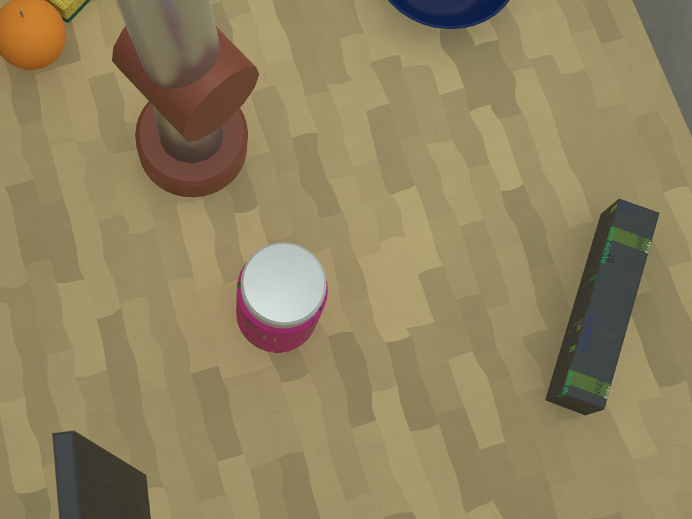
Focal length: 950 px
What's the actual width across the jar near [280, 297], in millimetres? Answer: 68 mm
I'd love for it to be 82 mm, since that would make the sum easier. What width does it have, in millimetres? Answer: 68 mm
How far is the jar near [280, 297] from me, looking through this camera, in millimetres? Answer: 724 mm
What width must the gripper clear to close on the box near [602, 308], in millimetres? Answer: 46 mm
